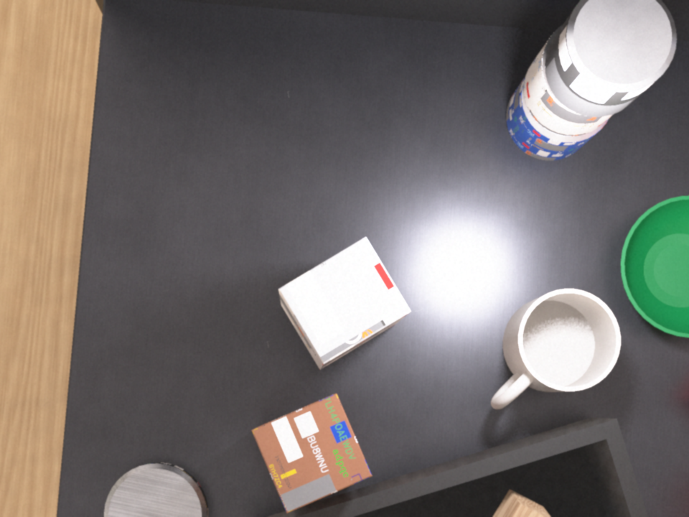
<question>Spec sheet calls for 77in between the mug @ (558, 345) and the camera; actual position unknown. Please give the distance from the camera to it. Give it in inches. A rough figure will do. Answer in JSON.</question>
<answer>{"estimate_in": 57}</answer>
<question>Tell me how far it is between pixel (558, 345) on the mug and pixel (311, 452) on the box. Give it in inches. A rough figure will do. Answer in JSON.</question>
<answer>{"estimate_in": 12}</answer>
